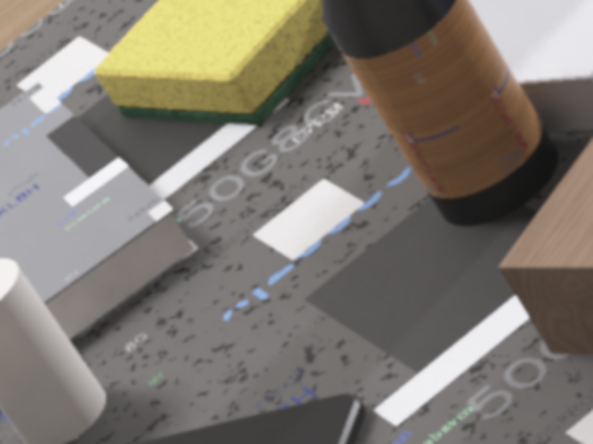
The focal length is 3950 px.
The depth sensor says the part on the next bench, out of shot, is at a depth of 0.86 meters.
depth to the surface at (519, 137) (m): 1.52
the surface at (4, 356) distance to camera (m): 1.54
